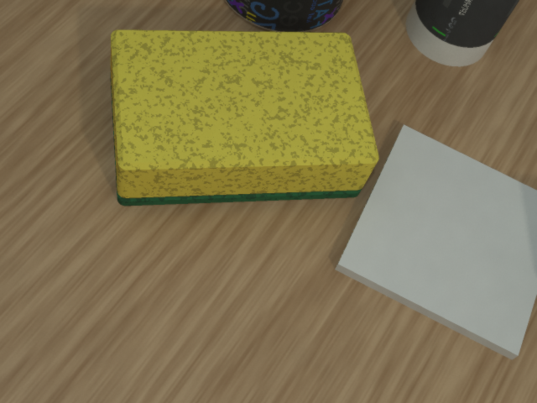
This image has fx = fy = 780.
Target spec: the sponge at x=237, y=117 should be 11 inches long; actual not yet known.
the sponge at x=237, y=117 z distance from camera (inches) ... 13
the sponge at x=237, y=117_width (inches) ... 3
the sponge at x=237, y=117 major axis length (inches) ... 4
